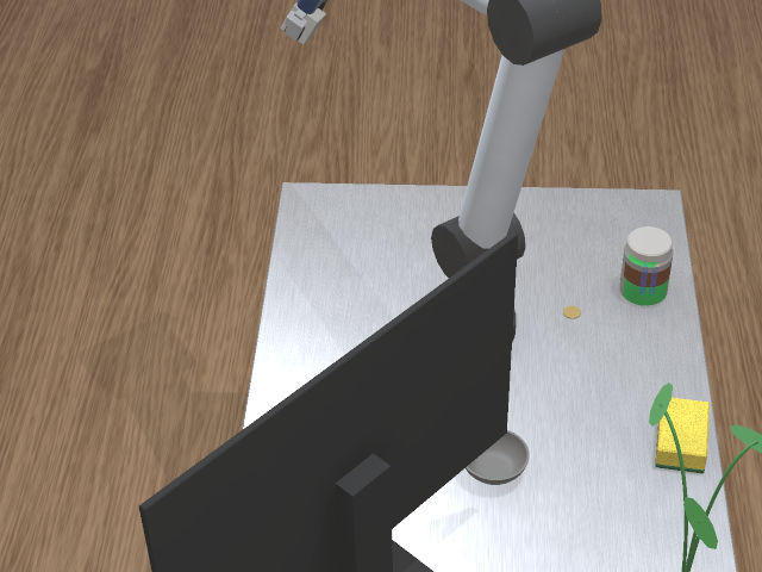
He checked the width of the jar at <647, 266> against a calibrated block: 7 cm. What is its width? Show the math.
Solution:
True span = 7.0 cm (your figure)
So the width is 7.0 cm.
